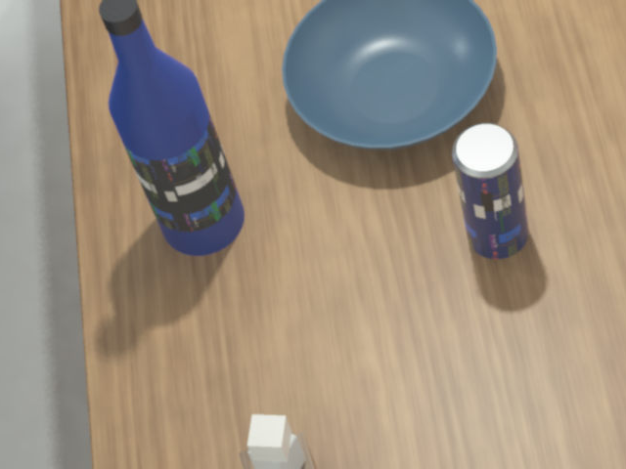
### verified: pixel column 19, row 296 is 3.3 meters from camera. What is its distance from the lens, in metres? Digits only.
3.3

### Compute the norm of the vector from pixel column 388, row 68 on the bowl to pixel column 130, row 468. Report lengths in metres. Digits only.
0.6

